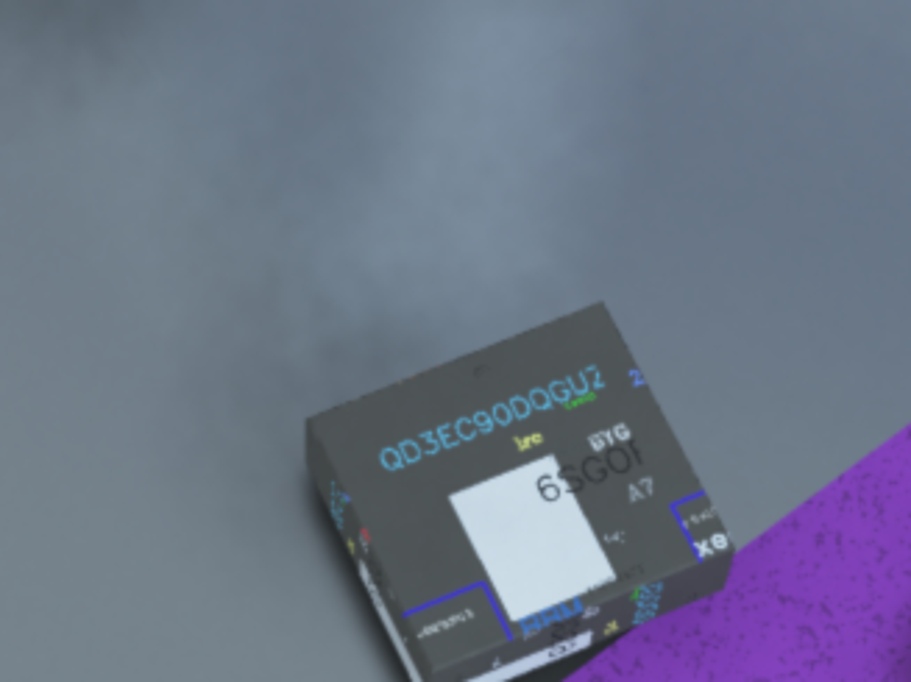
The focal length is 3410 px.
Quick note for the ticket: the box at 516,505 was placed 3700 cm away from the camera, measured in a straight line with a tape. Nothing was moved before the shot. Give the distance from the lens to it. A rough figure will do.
I think there's been a mix-up: it looks like 84 cm, not 3700 cm.
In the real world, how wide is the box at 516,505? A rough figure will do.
9 cm
